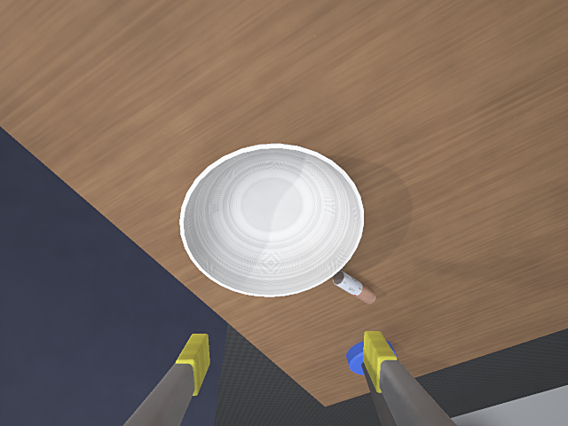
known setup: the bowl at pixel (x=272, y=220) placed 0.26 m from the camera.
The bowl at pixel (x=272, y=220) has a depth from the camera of 0.26 m.
